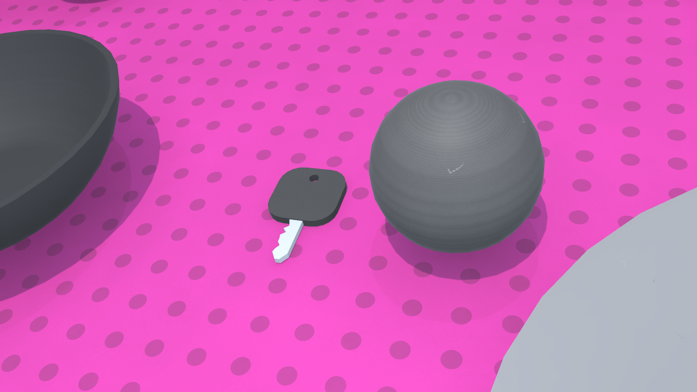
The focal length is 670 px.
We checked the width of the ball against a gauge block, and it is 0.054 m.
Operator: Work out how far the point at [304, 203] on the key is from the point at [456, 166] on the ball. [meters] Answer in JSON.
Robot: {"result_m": 0.081}
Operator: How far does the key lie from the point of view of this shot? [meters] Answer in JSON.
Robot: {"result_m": 0.257}
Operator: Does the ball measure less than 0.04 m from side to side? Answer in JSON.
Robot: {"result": false}
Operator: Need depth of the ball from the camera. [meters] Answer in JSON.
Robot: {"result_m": 0.193}
